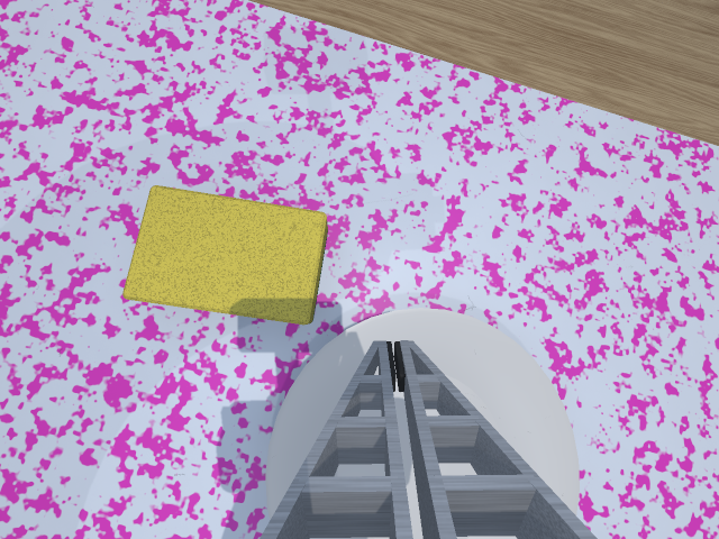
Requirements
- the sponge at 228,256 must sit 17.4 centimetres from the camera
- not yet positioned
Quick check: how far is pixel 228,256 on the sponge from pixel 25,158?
~18 centimetres
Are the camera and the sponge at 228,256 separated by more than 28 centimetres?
no
